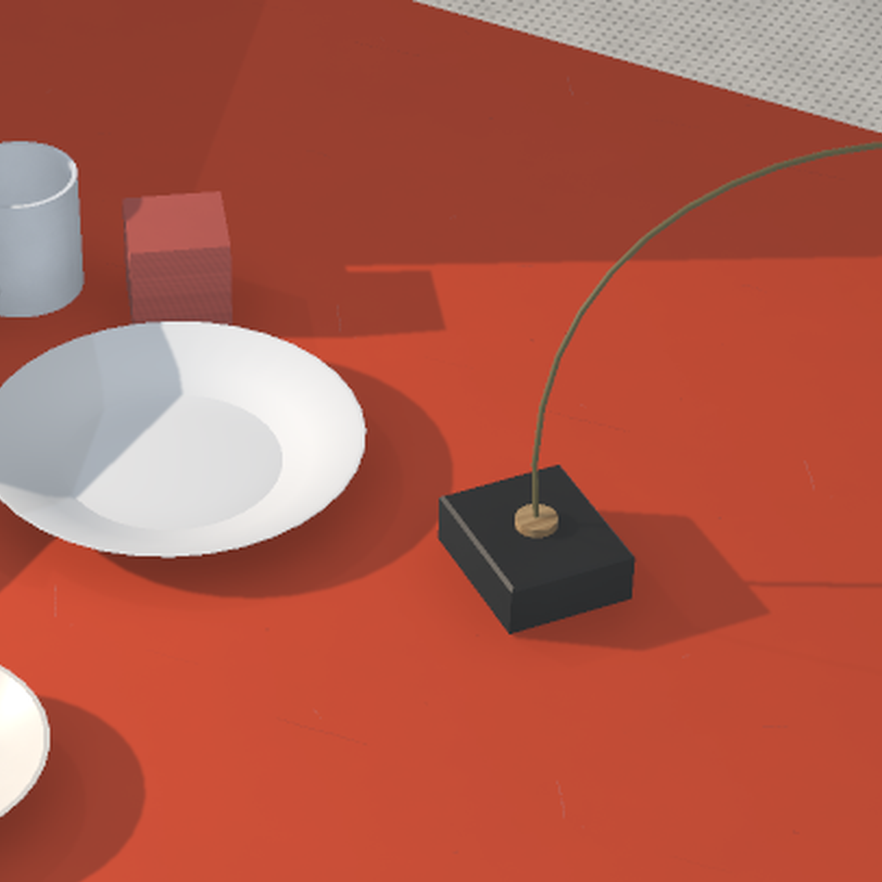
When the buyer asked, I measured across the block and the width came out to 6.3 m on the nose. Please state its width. That 6.3 m doesn't fit this picture. I'd estimate 0.06 m.
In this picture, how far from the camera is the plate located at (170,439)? About 1.84 m.
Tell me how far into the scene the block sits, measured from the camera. Its depth is about 1.89 m.
